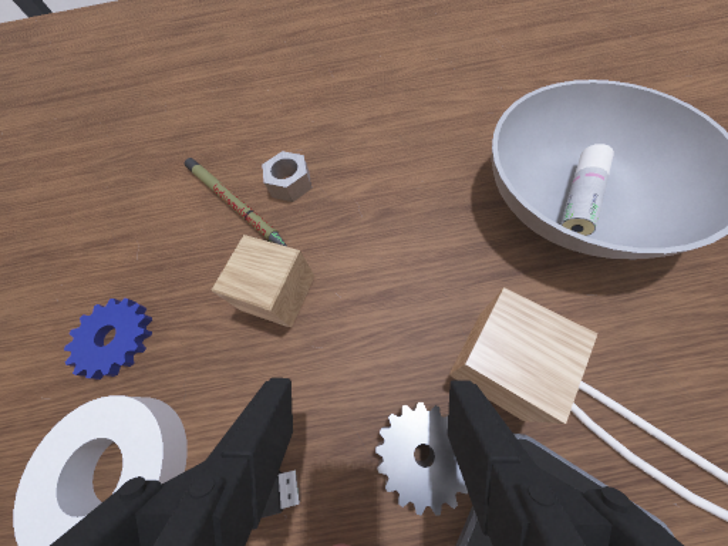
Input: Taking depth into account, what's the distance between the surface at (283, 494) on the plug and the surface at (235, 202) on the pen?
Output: 186 millimeters
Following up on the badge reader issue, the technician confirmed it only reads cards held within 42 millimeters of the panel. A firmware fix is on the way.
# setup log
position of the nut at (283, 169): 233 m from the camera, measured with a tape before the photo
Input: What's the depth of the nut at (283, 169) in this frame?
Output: I think there's been a mix-up: it looks like 233 millimeters, not 233 m.
